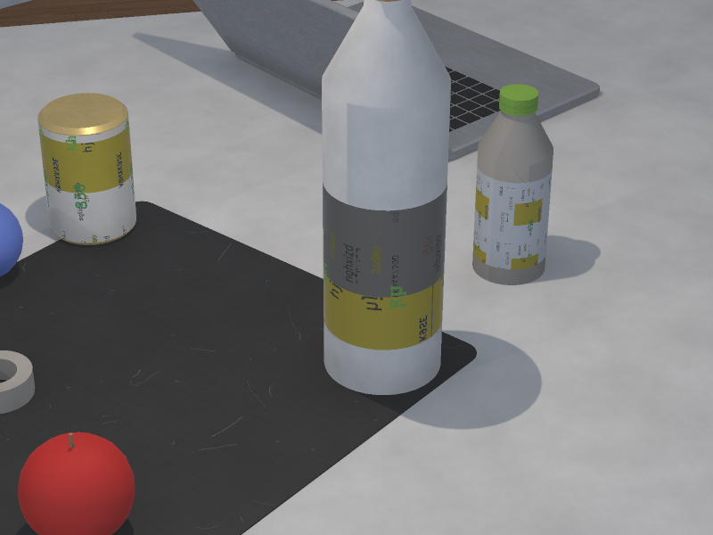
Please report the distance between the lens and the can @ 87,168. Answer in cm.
The range from the camera to the can @ 87,168 is 132.8 centimetres.
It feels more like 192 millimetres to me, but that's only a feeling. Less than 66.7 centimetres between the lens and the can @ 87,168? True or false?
false
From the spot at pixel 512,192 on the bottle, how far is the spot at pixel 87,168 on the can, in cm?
The straight-line distance between the spot at pixel 512,192 on the bottle and the spot at pixel 87,168 on the can is 34.7 centimetres.
